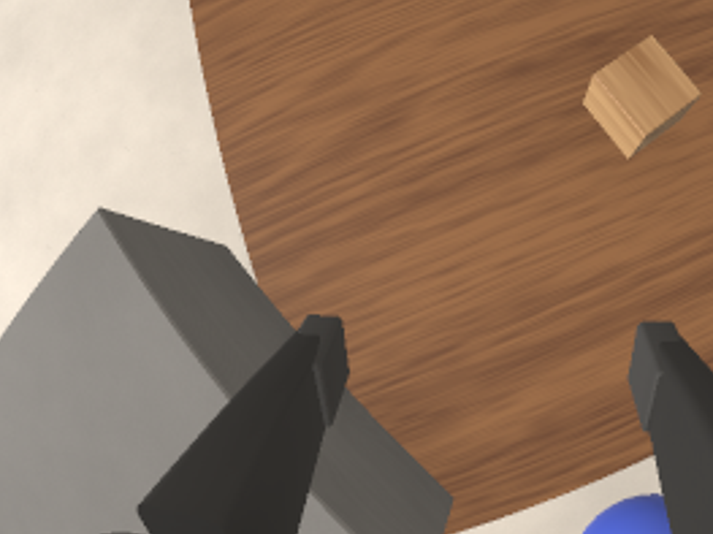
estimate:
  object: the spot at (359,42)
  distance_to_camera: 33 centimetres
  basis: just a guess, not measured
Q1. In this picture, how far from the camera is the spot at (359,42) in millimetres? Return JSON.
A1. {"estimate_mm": 237}

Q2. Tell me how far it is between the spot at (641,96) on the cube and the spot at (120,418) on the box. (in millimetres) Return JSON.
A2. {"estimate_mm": 199}

